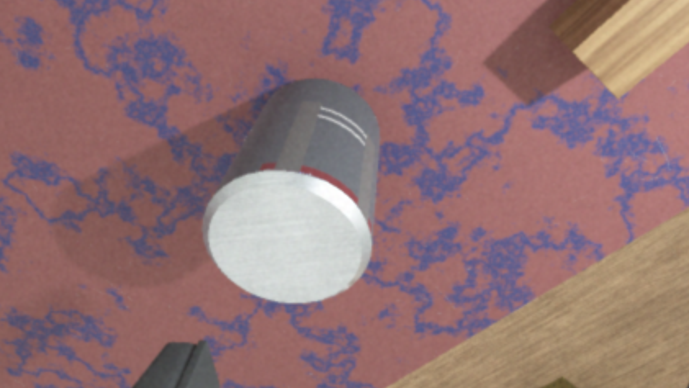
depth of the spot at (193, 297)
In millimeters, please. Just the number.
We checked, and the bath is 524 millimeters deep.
399

